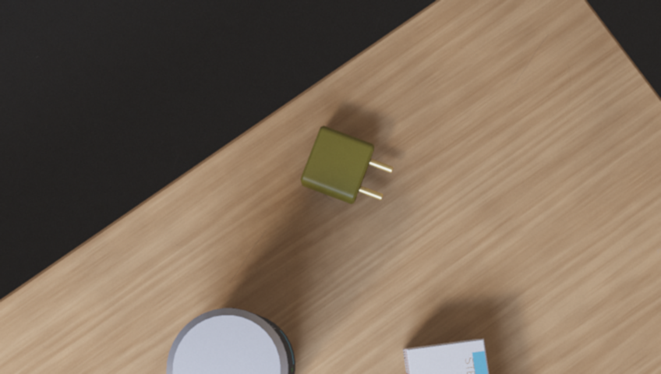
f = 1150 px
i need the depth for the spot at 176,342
Depth: 24.5 inches.
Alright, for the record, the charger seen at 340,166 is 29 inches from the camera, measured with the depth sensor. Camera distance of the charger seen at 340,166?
Based on your figure, 29 inches.
